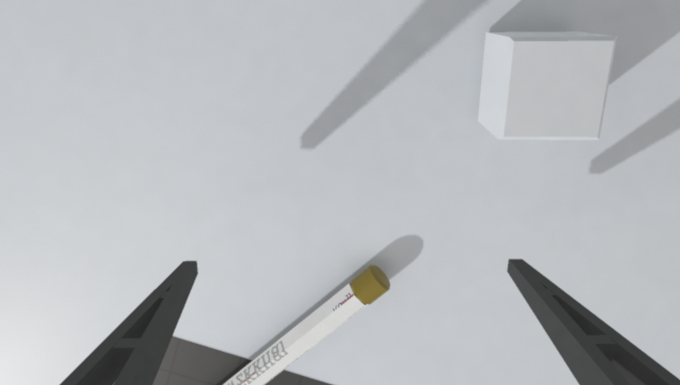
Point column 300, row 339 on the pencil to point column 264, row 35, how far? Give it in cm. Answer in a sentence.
Taking depth into account, point column 300, row 339 on the pencil and point column 264, row 35 are 10.5 cm apart.
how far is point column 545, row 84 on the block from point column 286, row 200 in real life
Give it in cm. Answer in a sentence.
Measured point to point, point column 545, row 84 on the block and point column 286, row 200 are 8.9 cm apart.
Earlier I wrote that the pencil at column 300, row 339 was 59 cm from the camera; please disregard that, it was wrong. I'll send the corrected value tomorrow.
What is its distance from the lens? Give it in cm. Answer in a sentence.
The depth of the pencil at column 300, row 339 is 18.6 cm.
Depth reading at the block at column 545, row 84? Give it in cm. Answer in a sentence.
The z-distance from the camera to the block at column 545, row 84 is 13.8 cm.
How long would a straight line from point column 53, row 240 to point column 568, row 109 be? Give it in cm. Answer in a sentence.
Point column 53, row 240 and point column 568, row 109 are 17.5 cm apart.
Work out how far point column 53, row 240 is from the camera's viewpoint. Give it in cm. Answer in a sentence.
Seen from the camera, point column 53, row 240 lies at a depth of 18.7 cm.
